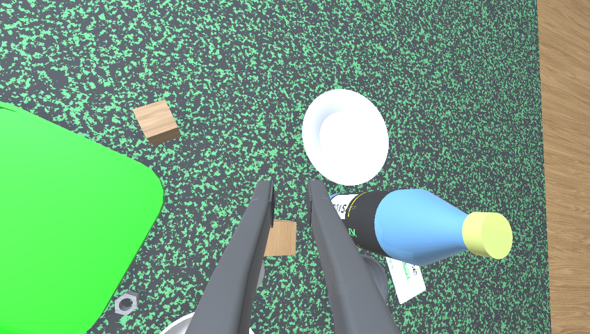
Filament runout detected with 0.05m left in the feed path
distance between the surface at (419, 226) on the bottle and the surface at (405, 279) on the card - 0.24m
